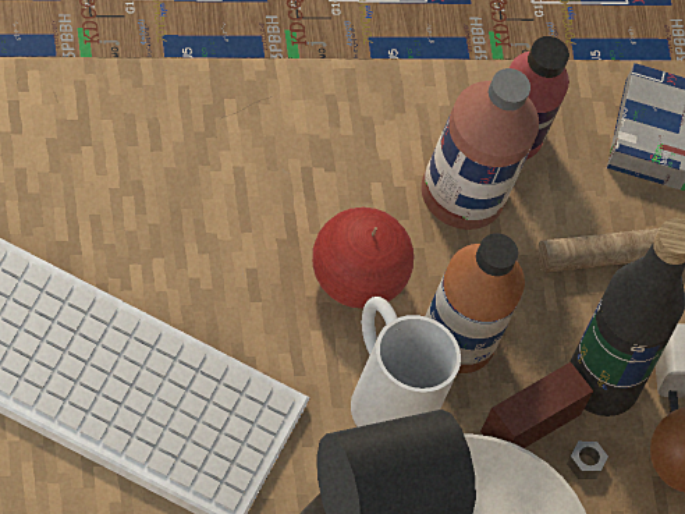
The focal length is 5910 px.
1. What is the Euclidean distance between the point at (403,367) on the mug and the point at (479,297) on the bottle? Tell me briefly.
Around 10 cm, point to point.
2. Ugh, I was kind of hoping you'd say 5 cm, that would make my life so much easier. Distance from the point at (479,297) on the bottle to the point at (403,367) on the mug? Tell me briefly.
I'd say 10 cm.
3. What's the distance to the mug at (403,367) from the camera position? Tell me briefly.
453 cm from the camera.
